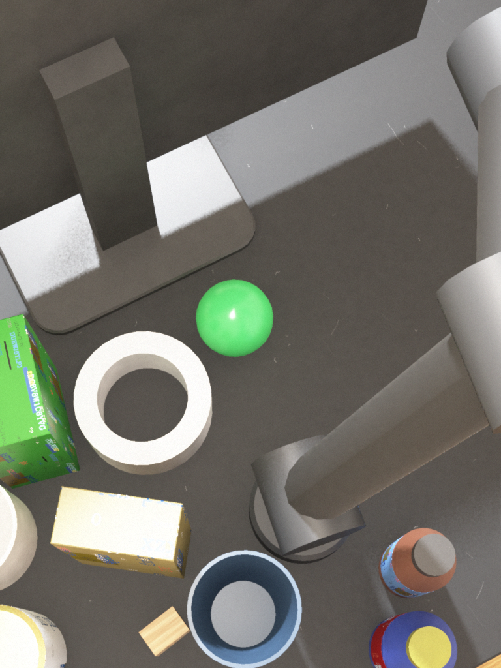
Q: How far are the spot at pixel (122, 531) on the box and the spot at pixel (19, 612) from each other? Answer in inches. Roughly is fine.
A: 4 in
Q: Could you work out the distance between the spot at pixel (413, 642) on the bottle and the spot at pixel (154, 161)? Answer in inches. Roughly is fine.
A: 19 in
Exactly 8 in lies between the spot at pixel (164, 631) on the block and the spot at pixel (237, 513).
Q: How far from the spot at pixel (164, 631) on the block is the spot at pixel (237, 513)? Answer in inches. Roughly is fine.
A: 8 in
